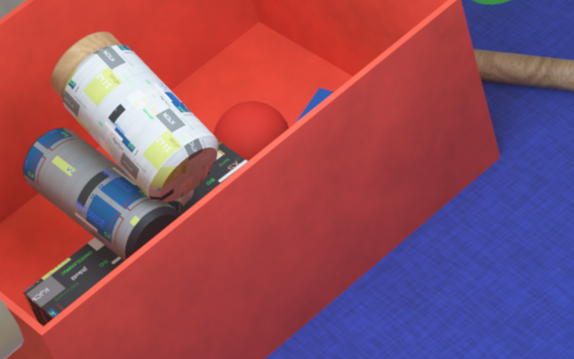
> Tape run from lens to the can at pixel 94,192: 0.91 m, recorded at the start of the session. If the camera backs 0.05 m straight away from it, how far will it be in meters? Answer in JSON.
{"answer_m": 0.96}
